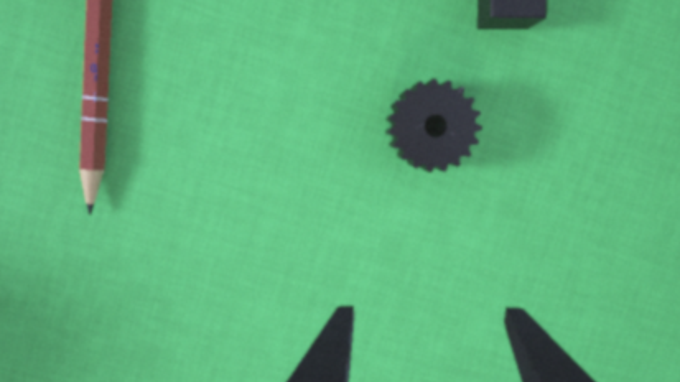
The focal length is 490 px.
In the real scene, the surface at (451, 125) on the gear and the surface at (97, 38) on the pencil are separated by 14 cm, point to point.
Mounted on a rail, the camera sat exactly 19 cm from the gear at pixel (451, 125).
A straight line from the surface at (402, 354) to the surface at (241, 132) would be 12.6 cm long.
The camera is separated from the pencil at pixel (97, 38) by 20.7 cm.
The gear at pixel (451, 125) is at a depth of 19 cm.
